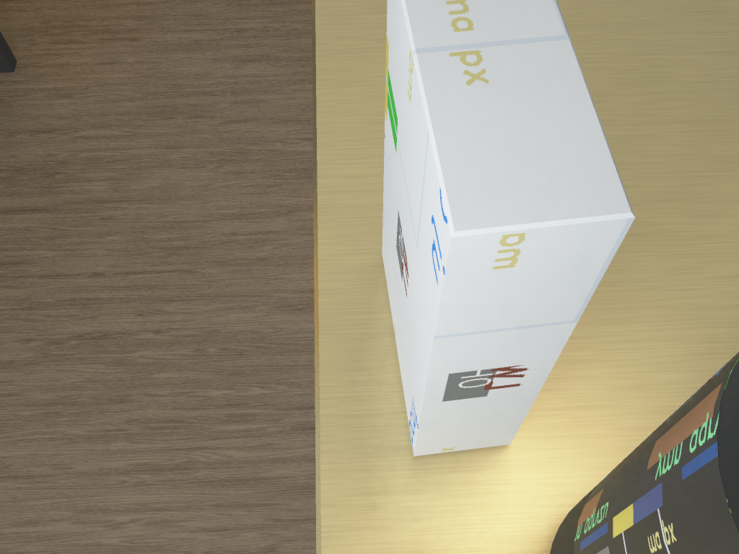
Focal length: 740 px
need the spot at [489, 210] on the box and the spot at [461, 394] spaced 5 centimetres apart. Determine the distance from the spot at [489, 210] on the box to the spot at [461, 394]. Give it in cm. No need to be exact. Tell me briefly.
~9 centimetres
